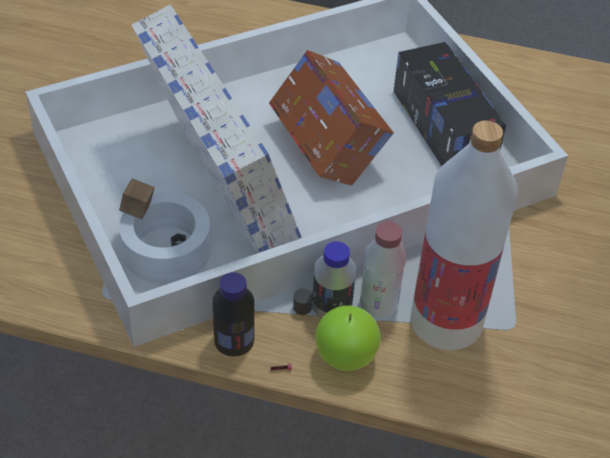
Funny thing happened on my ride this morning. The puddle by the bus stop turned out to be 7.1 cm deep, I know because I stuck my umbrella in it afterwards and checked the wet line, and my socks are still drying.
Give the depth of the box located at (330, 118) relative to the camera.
143 cm

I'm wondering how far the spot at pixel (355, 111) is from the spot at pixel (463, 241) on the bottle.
32 cm

